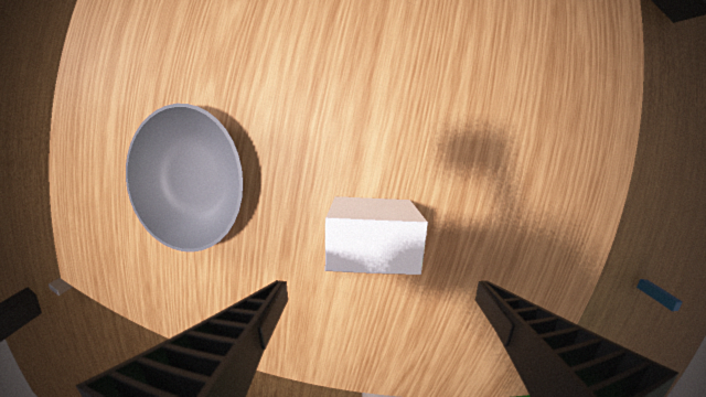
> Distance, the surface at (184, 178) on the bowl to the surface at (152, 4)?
197mm
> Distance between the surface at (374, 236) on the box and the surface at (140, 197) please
222mm
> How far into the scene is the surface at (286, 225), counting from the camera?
252mm
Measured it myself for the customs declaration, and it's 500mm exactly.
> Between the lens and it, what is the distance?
500mm
